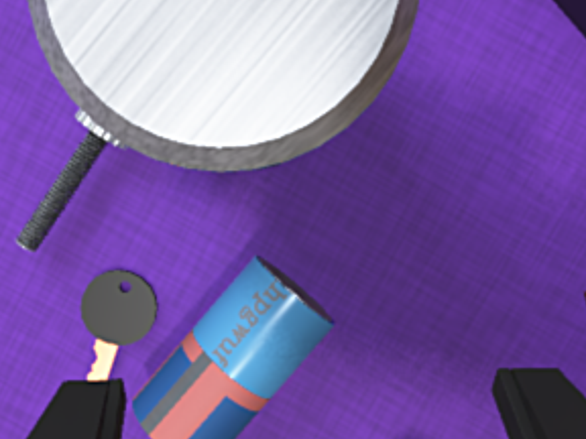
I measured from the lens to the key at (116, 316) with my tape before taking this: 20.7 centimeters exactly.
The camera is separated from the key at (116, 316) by 20.7 centimeters.
